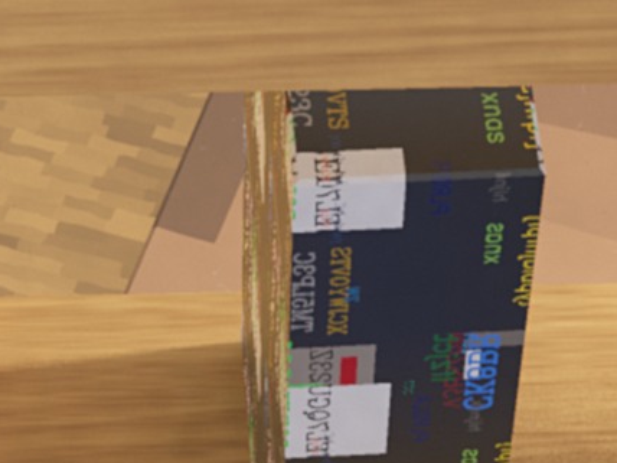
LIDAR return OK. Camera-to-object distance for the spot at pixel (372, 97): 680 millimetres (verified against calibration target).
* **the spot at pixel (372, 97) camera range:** 680 millimetres
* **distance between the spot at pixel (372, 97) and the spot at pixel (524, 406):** 268 millimetres
